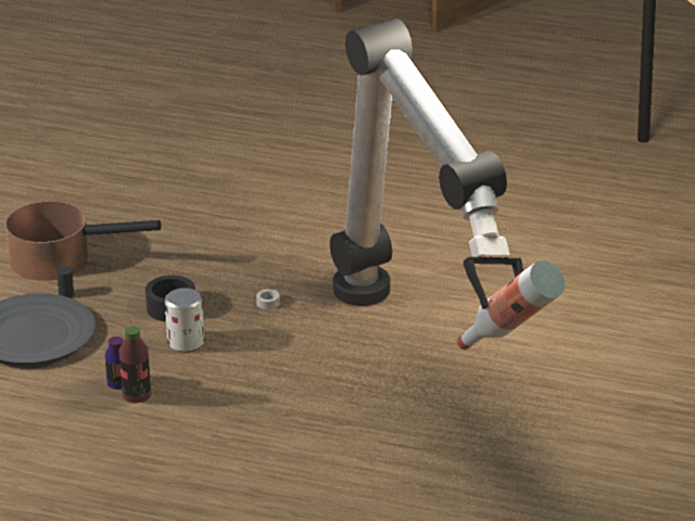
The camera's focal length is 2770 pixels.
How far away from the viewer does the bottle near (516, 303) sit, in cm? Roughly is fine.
511 centimetres
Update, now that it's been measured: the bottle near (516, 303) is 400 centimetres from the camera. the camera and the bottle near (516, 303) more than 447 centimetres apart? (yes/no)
No
